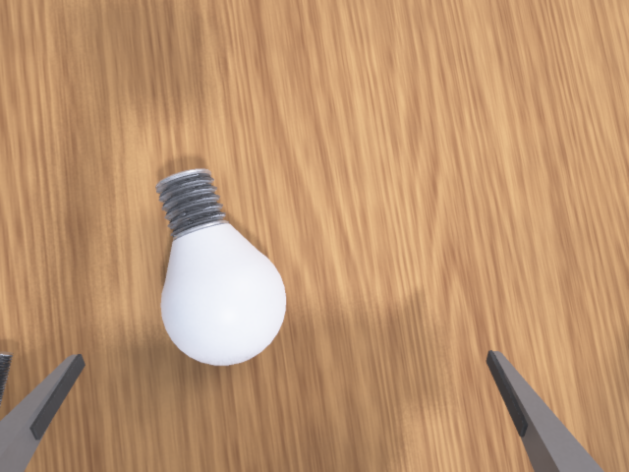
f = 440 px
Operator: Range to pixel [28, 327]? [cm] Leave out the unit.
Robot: 13.1
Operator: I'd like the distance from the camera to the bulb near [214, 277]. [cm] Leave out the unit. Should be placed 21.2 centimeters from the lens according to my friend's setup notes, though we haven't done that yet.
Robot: 11.2
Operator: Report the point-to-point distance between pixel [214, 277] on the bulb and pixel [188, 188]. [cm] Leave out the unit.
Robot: 2.8
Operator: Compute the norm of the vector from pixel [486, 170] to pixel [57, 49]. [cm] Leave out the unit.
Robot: 15.6
